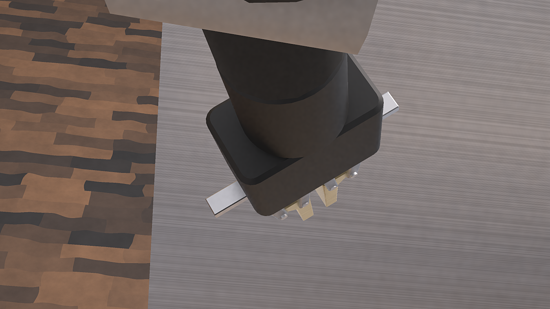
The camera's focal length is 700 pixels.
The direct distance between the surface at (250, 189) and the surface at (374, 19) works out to 0.323 m.
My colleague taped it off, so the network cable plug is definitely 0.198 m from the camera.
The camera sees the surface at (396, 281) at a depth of 0.821 m.
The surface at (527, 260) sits 0.803 m from the camera.
